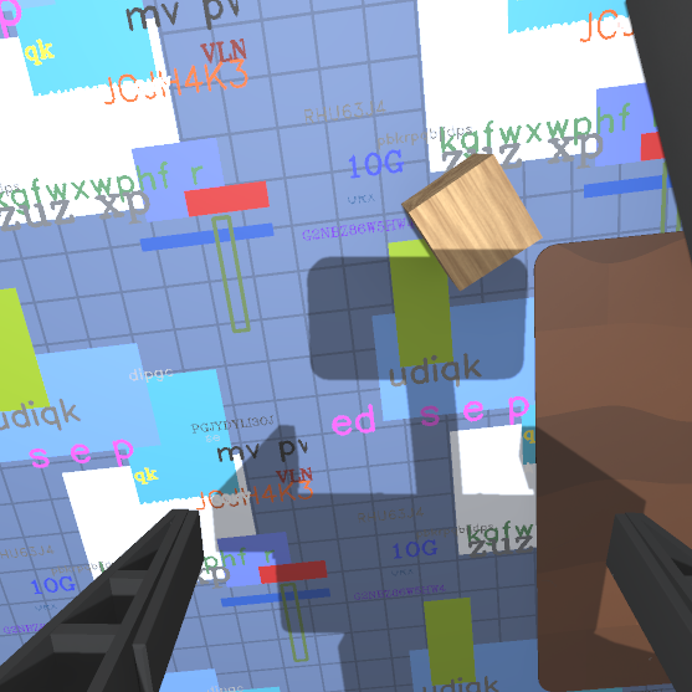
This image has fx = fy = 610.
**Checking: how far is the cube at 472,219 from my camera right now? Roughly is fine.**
8 inches

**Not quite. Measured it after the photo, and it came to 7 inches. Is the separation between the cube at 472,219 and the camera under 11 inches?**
yes

